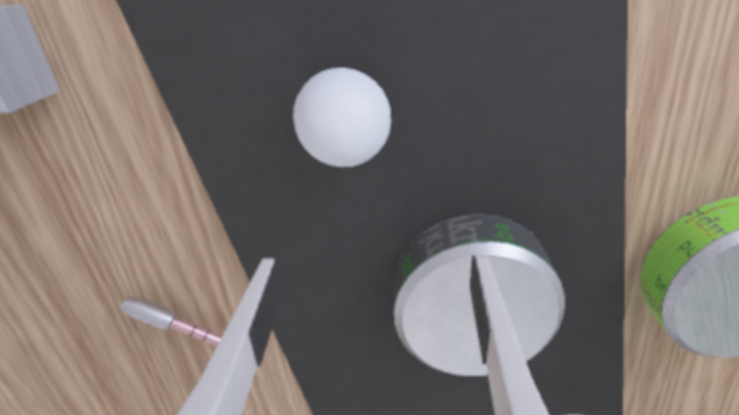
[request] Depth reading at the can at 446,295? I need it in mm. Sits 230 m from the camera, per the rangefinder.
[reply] It looks closer to 228 mm, so I'd double-check that 230 m.
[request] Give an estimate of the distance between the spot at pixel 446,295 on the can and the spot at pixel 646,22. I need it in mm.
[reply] 148 mm
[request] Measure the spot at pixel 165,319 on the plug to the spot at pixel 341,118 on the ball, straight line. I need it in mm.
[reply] 168 mm
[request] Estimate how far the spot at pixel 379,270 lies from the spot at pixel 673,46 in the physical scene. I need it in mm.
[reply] 175 mm
